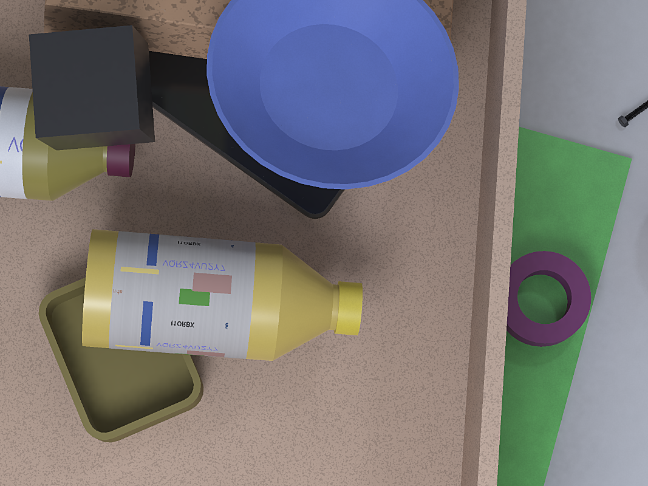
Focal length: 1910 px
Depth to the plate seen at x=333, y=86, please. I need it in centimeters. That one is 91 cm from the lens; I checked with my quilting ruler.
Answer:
91 cm
